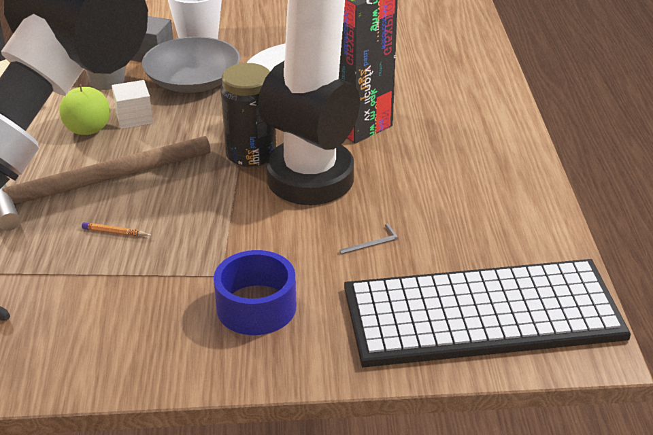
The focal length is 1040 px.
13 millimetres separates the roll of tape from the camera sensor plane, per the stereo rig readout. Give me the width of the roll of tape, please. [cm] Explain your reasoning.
13 millimetres can't be right, so I'll go by the picture.
Distance from the camera ~ 116.4 cm
Edge pixels: (214, 293), (295, 291)
Apparent size = sqrt((295 - 214)**2 + (293 - 291)**2) = 81 px
Physical size = distance from the camera * apparent size / focal length = 116.4 * 81 / 1040 = 9.1 cm
